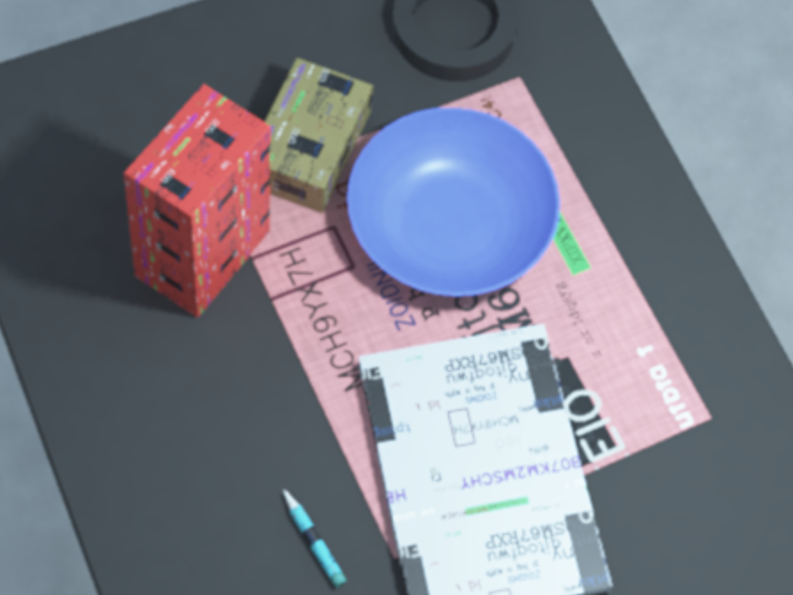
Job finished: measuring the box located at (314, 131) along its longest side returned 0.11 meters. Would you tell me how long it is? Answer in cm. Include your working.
Actual span ≈ 11.0 cm (as stated)
So the length is 11.0 cm.
